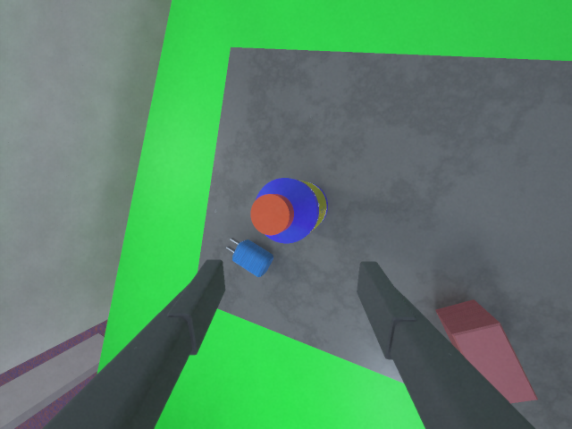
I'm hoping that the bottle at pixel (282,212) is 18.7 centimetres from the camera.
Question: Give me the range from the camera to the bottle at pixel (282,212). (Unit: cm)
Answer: 16

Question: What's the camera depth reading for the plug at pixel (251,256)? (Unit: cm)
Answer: 26.9

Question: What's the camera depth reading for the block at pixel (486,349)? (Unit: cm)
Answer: 19.2

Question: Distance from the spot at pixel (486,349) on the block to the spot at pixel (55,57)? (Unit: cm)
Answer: 72.5

